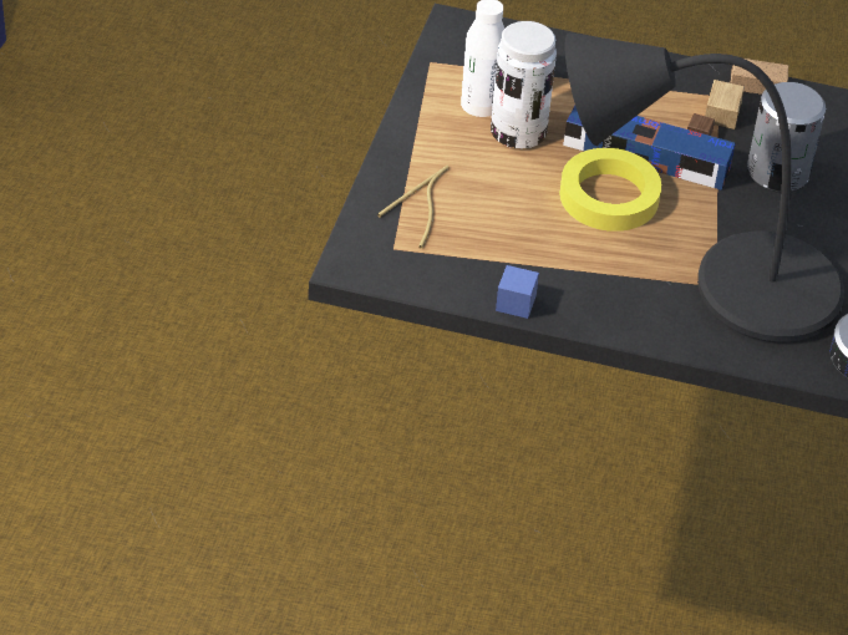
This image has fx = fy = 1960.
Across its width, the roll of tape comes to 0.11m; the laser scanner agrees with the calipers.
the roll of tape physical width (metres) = 0.11
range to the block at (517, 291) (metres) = 1.99
